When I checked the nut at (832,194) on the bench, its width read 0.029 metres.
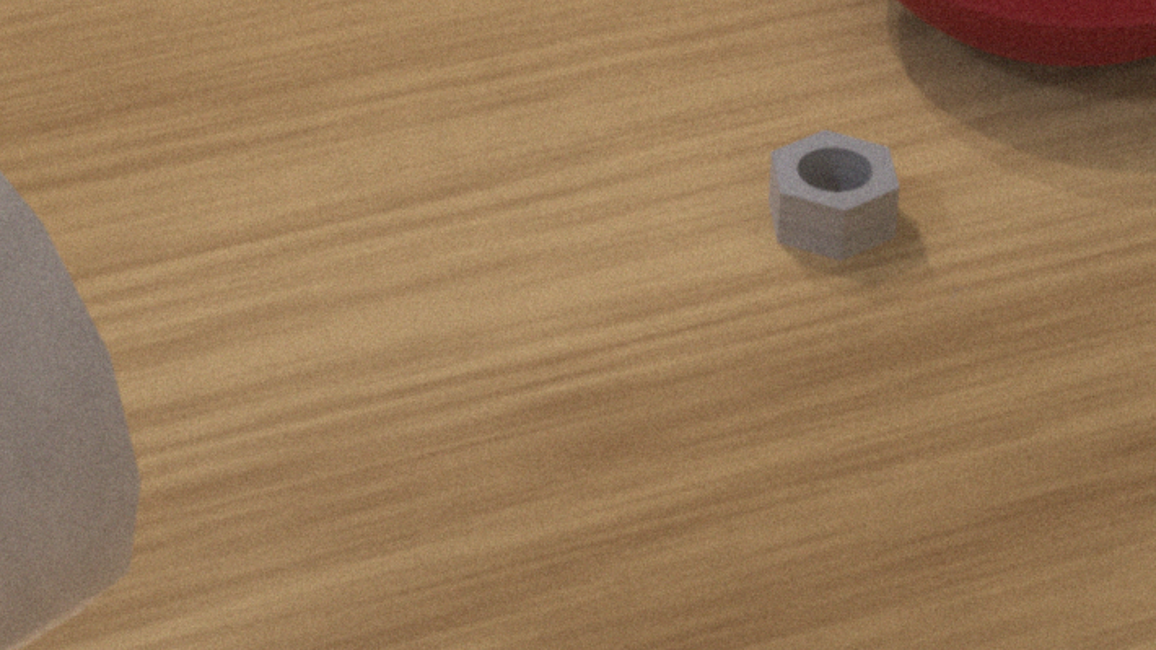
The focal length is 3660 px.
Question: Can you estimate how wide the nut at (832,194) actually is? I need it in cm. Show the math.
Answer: True span = 2.9 cm, as given
So the width is 2.9 cm.
